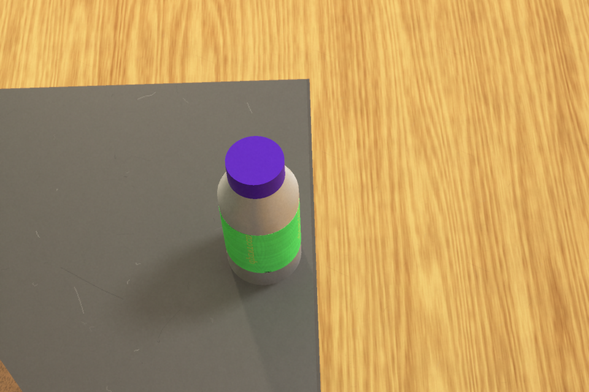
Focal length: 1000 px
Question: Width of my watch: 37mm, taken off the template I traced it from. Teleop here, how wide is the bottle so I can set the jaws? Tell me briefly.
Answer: Around 42mm across.

